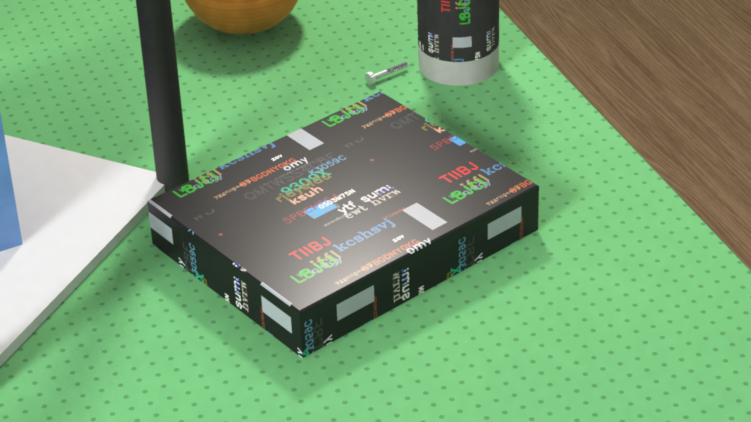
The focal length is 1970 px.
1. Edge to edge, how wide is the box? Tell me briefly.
roughly 5.9 inches
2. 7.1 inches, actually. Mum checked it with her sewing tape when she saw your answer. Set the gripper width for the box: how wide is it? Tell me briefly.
7.1 inches
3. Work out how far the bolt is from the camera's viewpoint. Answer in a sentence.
The camera is 50.7 inches from the bolt.
